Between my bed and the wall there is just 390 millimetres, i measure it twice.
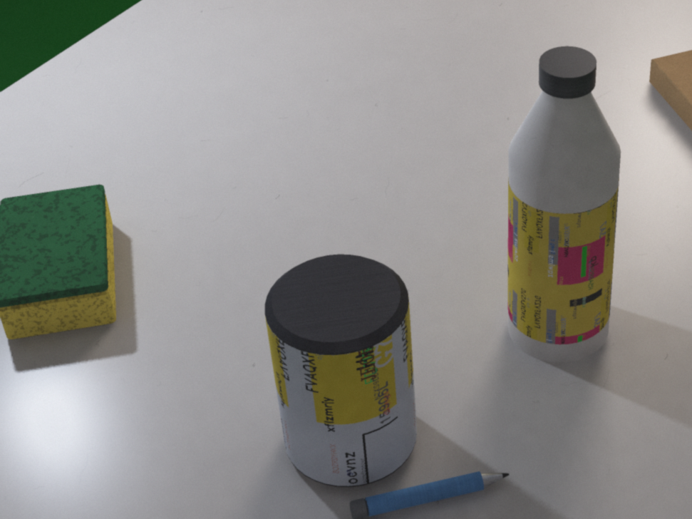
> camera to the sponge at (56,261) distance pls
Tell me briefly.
Close to 847 millimetres.
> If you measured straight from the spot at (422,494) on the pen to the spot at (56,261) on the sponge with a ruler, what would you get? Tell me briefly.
Around 281 millimetres, point to point.
